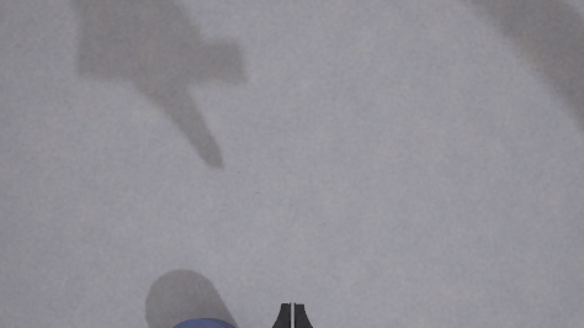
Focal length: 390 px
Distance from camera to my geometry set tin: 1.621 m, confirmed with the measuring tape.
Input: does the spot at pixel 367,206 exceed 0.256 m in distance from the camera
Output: nope
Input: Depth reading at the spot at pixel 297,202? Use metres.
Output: 0.228
